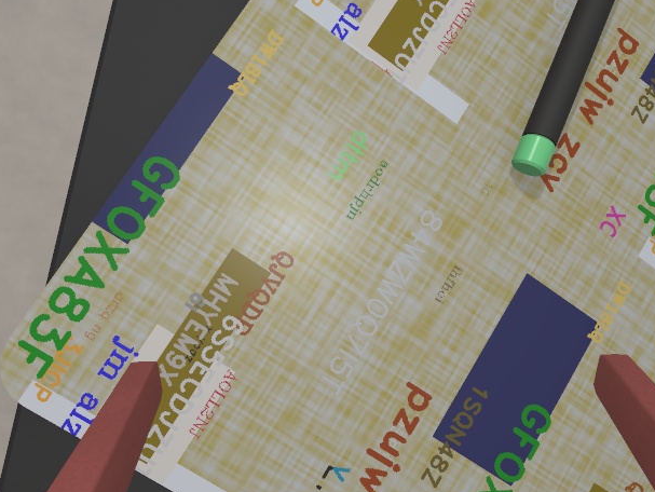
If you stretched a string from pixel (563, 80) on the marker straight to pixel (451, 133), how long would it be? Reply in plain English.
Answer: Going straight from pixel (563, 80) on the marker to pixel (451, 133) covers 1.8 in.
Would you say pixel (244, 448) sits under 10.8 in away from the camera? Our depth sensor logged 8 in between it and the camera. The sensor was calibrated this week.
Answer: Yes
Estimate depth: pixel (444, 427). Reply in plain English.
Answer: The depth of pixel (444, 427) is 8.5 in.
